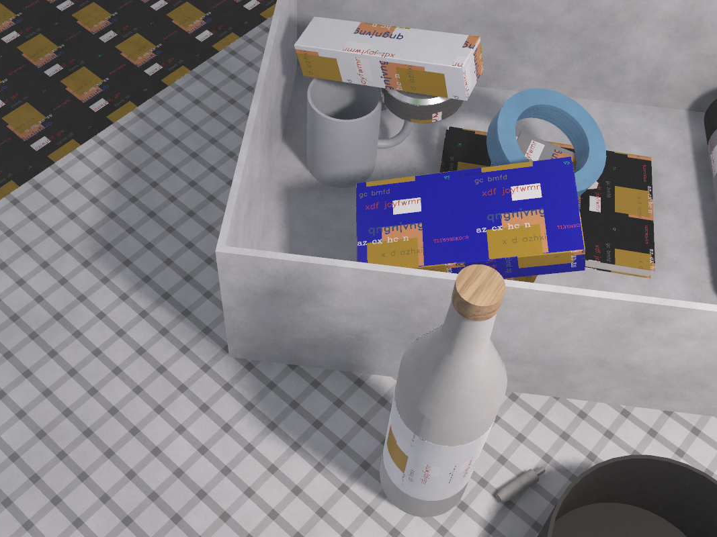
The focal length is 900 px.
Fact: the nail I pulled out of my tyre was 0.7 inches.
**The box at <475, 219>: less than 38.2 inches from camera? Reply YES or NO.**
YES

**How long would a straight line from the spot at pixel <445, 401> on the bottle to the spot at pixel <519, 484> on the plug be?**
That's roughly 8.3 inches.

